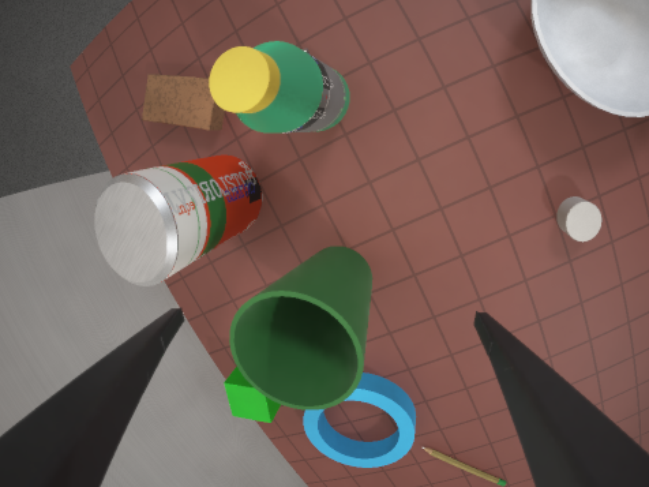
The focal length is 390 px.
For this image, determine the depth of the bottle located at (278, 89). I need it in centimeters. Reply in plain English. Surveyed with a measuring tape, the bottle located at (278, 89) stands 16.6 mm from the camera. I think there's been a mix-up: it looks like 16.6 cm, not 16.6 mm.
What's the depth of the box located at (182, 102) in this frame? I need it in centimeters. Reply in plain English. Approximately 27.7 cm.
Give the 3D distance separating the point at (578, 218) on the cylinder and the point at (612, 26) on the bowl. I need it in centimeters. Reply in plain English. roughly 15 cm
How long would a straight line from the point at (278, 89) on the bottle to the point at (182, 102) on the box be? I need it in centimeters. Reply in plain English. Around 14.9 cm, point to point.
